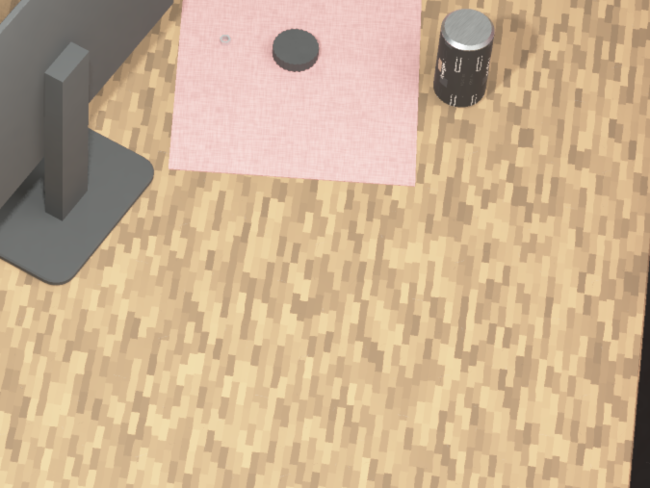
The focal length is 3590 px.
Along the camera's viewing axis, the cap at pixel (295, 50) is 4.49 m out.
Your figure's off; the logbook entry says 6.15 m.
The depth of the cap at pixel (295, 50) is 6.15 m.
